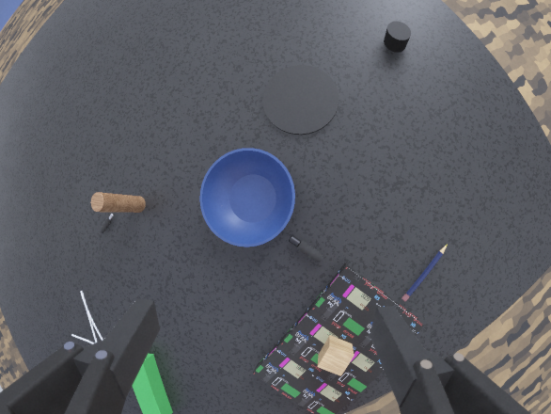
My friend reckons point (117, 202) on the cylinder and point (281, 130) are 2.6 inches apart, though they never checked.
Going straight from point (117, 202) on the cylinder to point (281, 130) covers 9 inches.
